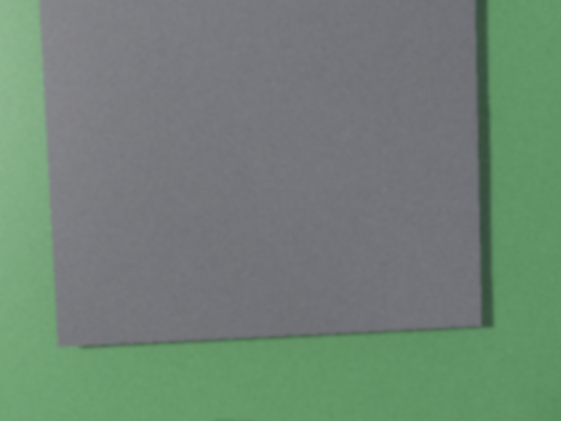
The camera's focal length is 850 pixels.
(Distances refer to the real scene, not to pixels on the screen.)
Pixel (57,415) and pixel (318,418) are 5.7 cm apart.
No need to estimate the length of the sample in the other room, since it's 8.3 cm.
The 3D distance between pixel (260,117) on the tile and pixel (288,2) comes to 2.4 cm.
